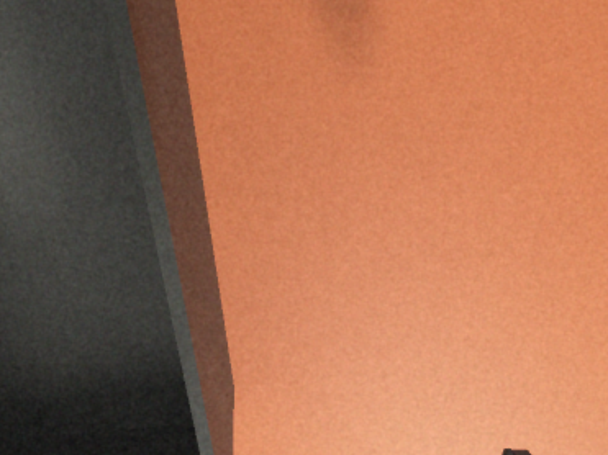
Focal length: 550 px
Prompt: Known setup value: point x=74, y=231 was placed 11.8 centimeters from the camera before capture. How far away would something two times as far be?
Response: 23.6 centimeters

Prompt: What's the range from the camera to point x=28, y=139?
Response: 10.8 centimeters

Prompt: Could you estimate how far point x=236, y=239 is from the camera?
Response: 12.6 centimeters

